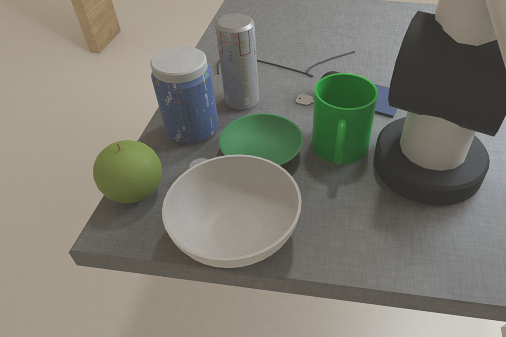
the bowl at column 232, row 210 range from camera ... 51 cm
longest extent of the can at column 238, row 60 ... 14 cm
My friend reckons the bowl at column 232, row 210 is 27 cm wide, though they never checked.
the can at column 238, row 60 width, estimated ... 5 cm
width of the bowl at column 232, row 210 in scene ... 15 cm
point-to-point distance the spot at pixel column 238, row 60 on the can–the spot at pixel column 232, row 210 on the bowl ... 22 cm
